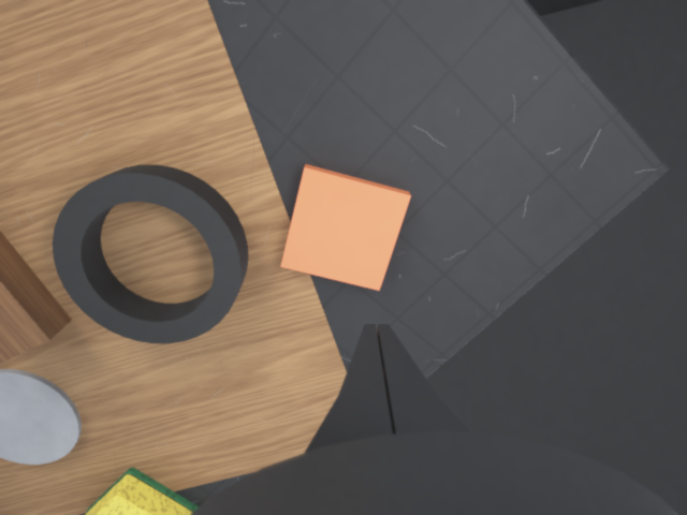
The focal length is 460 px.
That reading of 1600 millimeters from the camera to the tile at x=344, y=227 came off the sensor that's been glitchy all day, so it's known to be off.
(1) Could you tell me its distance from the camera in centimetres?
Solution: 27.4
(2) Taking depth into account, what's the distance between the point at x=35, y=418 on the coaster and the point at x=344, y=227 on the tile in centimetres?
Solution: 26.9
